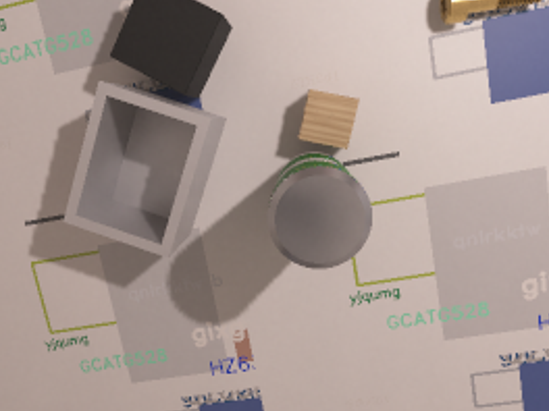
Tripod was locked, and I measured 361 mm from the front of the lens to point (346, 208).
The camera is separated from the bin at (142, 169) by 530 mm.
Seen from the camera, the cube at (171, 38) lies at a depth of 449 mm.
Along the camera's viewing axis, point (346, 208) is 361 mm out.
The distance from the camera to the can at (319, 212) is 362 mm.
